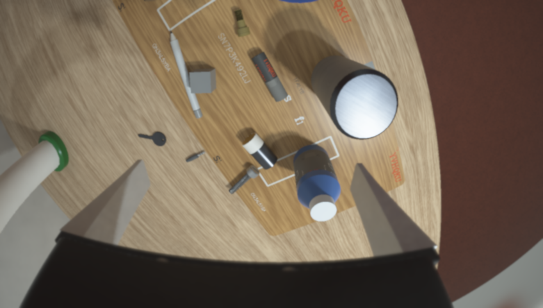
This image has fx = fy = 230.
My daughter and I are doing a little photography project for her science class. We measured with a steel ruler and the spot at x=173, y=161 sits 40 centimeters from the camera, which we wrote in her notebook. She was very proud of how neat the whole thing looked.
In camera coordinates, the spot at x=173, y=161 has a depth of 40 centimeters.
